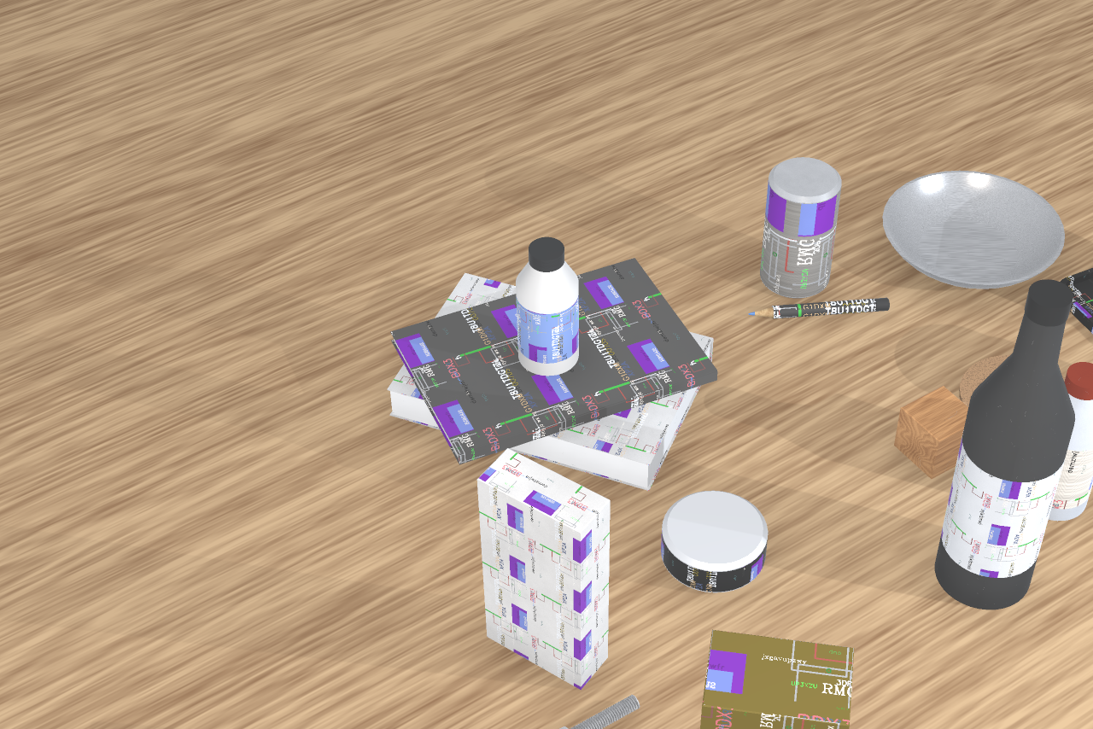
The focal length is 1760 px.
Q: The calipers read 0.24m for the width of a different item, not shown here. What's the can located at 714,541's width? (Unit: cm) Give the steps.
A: Depth ≈ 140.5 cm
Edges: (661, 541), (767, 541)
Apparent size = 767 − 661 = 106 px
True size = depth × apparent size ÷ focal length = 140.5 × 106 ÷ 1760 = 8.5 cm
